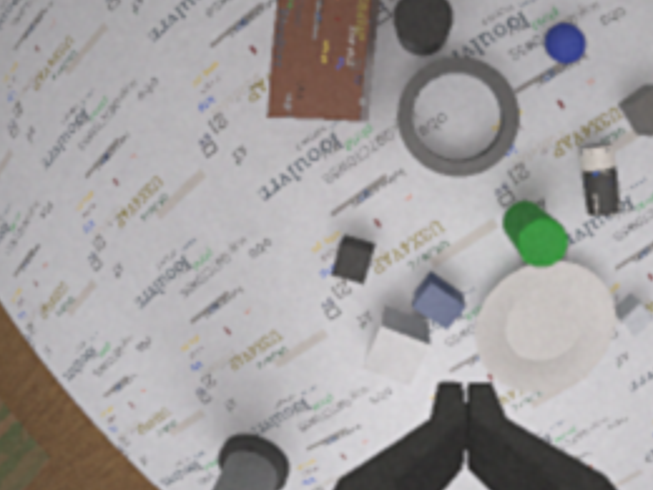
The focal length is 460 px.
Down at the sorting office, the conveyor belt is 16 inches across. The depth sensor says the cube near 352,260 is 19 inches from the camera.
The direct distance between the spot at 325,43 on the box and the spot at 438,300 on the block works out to 11 inches.
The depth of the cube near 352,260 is 19 inches.
